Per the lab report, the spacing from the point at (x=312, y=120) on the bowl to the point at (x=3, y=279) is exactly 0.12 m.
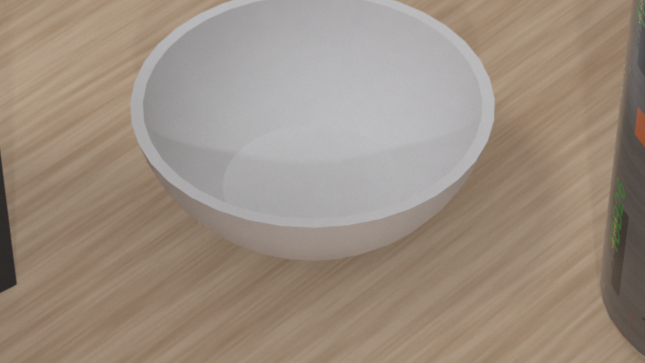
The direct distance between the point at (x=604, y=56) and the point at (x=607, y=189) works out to 0.07 m.
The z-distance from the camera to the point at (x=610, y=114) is 0.78 m.
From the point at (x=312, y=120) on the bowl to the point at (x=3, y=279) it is 0.12 m.
